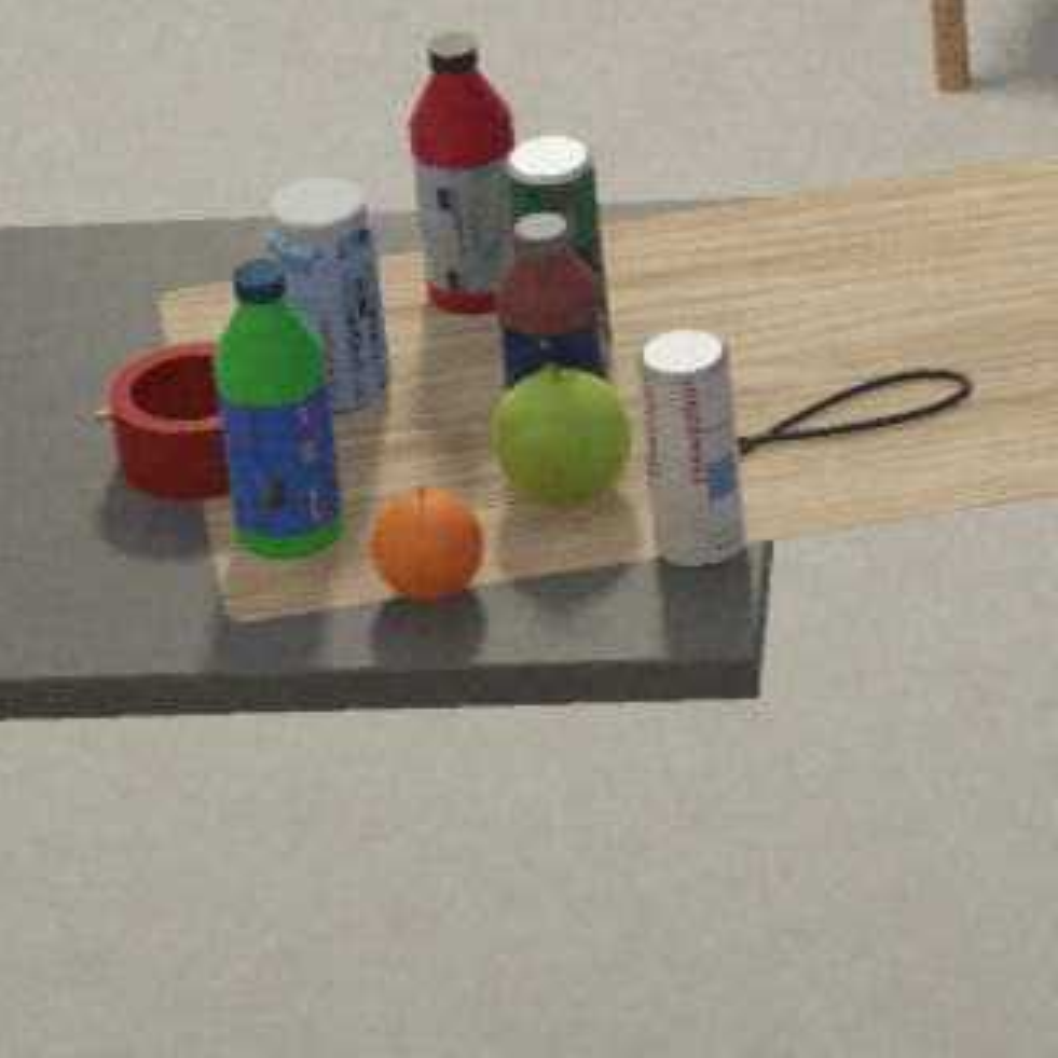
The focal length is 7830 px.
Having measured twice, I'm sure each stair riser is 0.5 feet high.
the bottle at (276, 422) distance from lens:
14.9 feet
